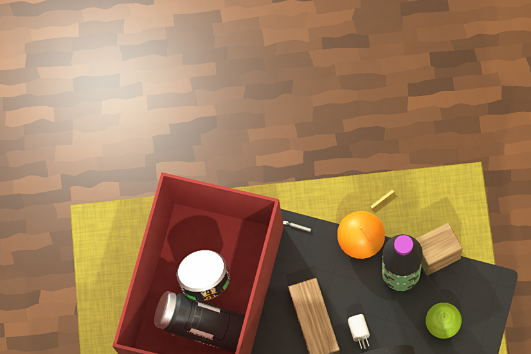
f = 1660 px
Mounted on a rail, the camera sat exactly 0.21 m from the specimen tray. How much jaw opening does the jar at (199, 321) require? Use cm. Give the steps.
Depth ≈ 275.5 cm
Edge pixels: (192, 340), (205, 301)
Apparent size = √((205 - 192)² + (340 - 301)²) = 41 px
True size = depth · apparent size / focal length = 275.5 · 41 / 1660 = 6.8 cm
